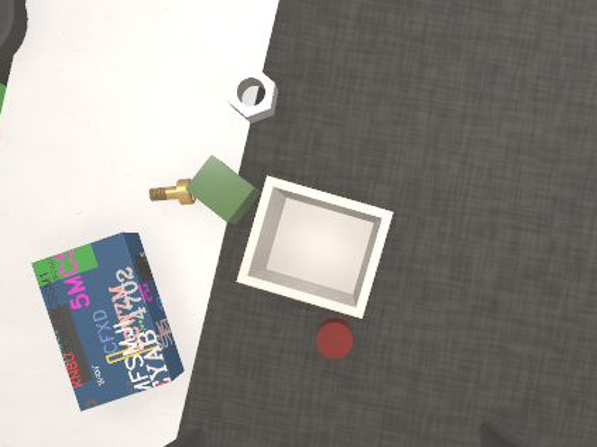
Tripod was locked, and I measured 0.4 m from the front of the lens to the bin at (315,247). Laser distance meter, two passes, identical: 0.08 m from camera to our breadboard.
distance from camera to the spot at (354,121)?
It's 0.4 m away.

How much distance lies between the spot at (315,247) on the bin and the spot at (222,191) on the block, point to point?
Straight line: 0.09 m.

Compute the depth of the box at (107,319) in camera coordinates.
Depth: 0.38 m.

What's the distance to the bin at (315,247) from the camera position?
Depth: 0.4 m.

